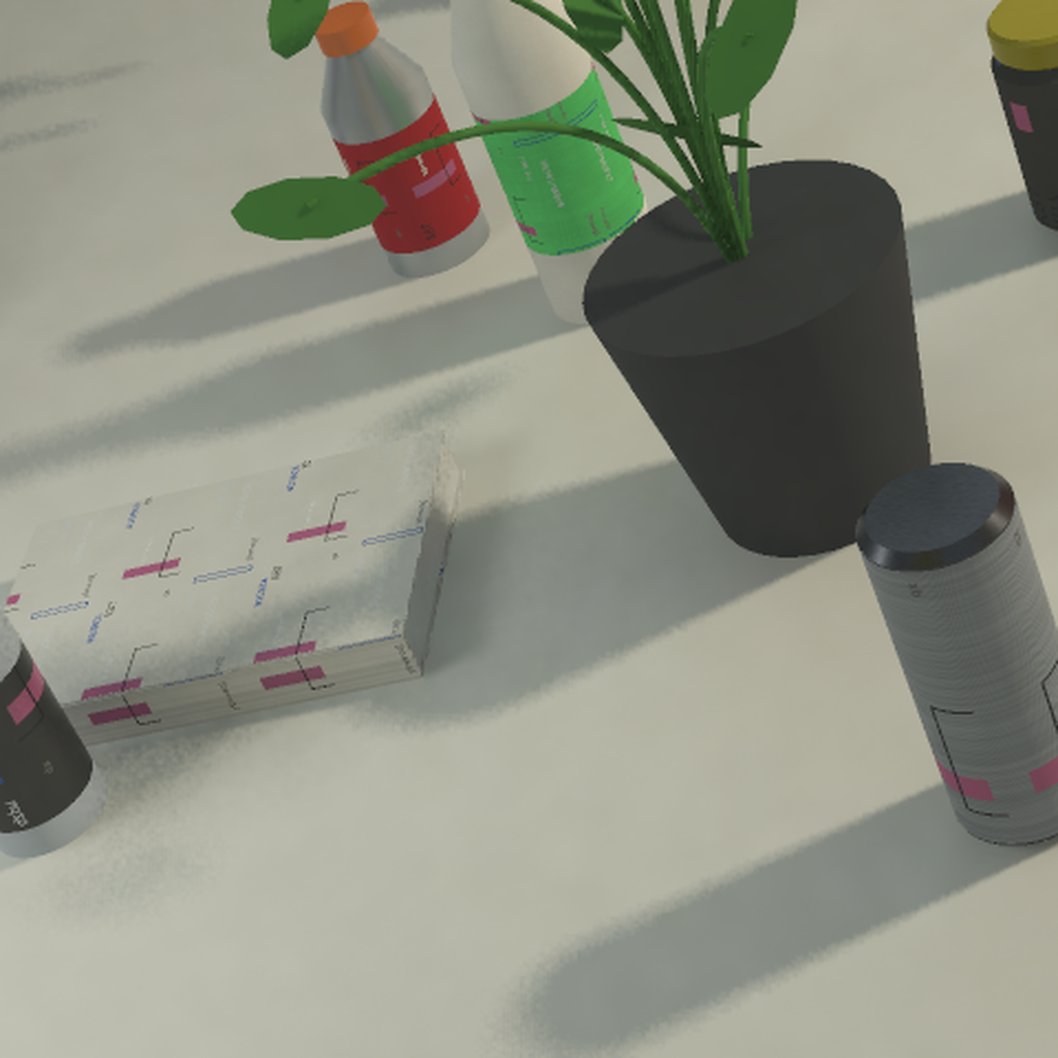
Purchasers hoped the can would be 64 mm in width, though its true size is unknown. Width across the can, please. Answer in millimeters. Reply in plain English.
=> Width-wise, the can comes in at 52 mm.
